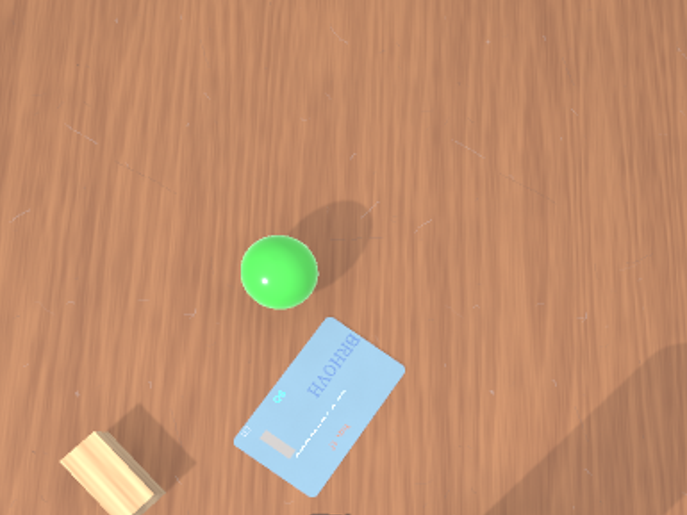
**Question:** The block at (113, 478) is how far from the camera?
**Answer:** Around 373 mm.

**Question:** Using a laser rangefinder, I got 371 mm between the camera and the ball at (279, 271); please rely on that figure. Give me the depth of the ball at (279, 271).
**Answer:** 371 mm.

